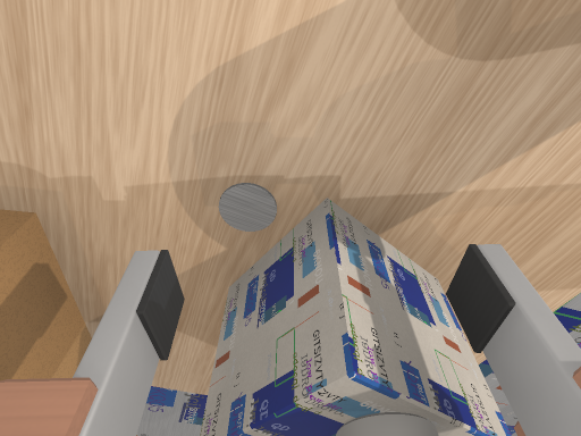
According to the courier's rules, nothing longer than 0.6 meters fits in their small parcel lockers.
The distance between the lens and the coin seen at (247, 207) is 0.14 meters.
